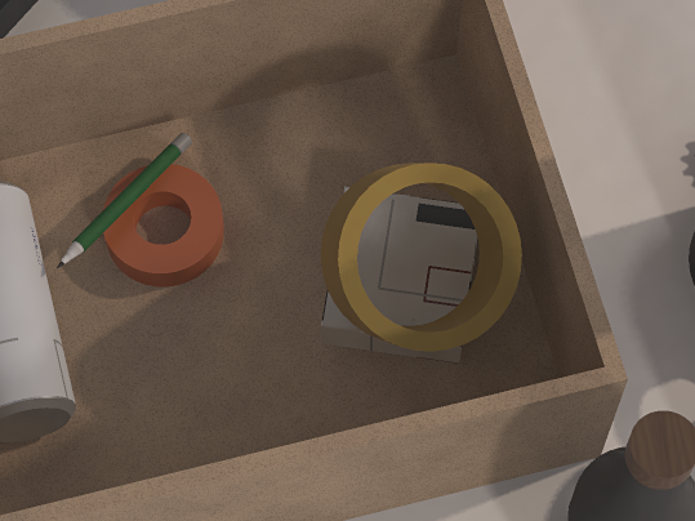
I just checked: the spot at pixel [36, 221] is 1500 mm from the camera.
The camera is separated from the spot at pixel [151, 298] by 1478 mm.
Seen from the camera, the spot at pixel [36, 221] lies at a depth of 1500 mm.
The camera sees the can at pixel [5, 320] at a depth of 1402 mm.
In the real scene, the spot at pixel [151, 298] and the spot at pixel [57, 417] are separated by 115 mm, point to point.
